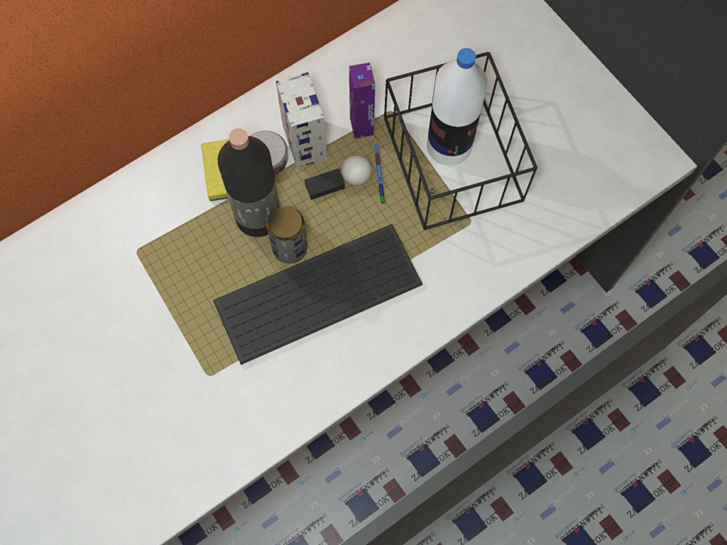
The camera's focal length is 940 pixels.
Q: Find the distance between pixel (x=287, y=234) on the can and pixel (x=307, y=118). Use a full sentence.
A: Going straight from pixel (x=287, y=234) on the can to pixel (x=307, y=118) covers 0.21 m.
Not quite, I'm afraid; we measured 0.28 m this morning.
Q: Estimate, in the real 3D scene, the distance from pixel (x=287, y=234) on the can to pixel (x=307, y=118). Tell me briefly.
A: Pixel (x=287, y=234) on the can and pixel (x=307, y=118) are 0.28 m apart.
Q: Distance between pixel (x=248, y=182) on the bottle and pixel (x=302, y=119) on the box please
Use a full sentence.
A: In the real scene, pixel (x=248, y=182) on the bottle and pixel (x=302, y=119) on the box are separated by 0.25 m, point to point.
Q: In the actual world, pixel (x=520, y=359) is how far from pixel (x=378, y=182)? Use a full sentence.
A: Measured in 3D, the distance from pixel (x=520, y=359) to pixel (x=378, y=182) is 1.13 m.
